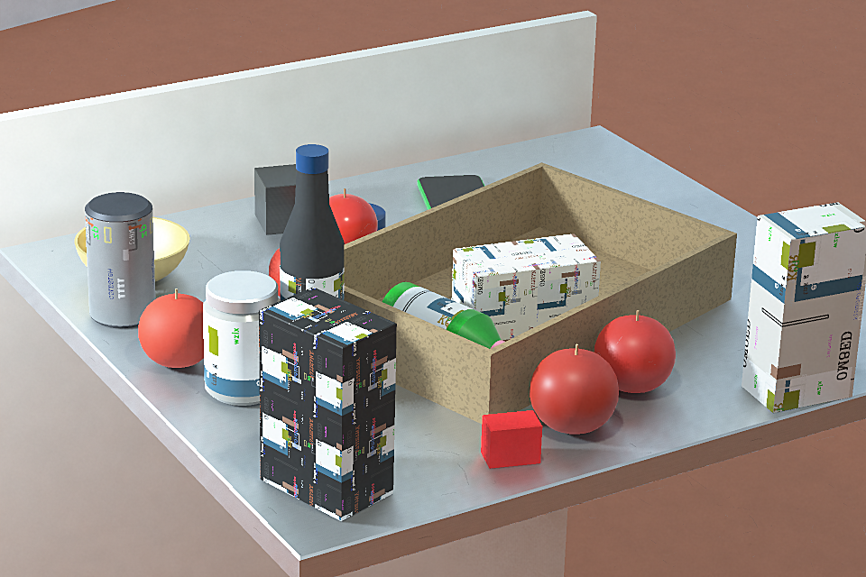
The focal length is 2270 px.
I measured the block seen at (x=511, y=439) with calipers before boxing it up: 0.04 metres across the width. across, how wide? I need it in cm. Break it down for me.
Actual size ≈ 4.0 cm (from the question)
There's nothing to calculate: the width is 4.0 cm.
